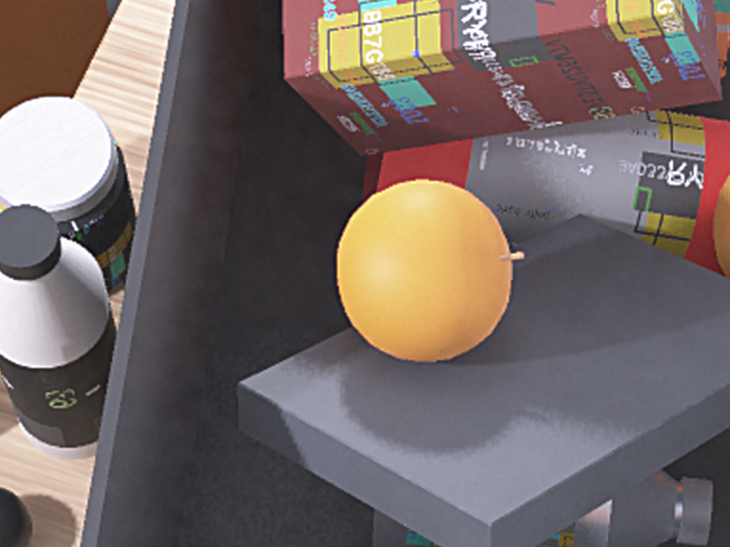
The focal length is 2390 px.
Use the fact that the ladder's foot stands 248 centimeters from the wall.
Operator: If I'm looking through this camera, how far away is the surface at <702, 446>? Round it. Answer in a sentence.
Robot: The camera is 114 centimeters from the surface at <702, 446>.
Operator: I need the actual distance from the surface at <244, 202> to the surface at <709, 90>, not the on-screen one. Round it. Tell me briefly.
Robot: Somewhere around 27 centimeters.
